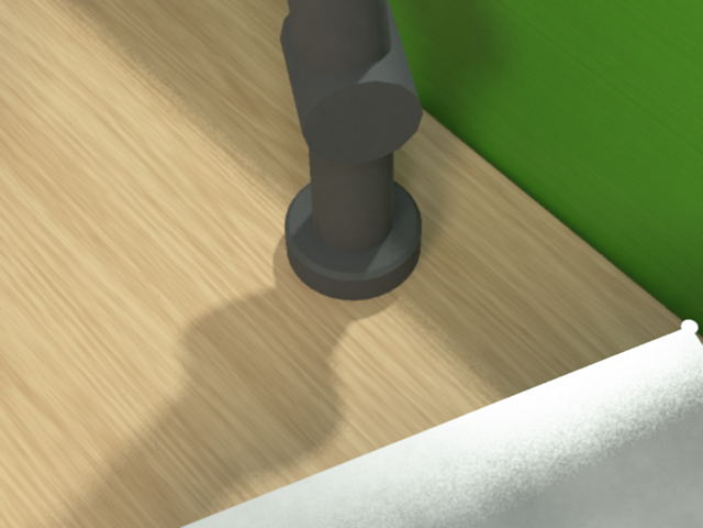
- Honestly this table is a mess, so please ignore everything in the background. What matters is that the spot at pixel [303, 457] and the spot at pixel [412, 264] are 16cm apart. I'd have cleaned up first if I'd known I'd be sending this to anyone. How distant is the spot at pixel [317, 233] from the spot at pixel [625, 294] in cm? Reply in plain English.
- The segment joining the spot at pixel [625, 294] and the spot at pixel [317, 233] has a length of 21.8 cm.
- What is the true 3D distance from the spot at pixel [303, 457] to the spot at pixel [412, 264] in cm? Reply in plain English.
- The straight-line distance between the spot at pixel [303, 457] and the spot at pixel [412, 264] is 16 cm.
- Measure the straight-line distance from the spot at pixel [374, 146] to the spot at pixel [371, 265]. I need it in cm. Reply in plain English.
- The vector from the spot at pixel [374, 146] to the spot at pixel [371, 265] has a length of 12.5 cm.
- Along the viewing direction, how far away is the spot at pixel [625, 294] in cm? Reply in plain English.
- The camera sees the spot at pixel [625, 294] at a depth of 99.3 cm.
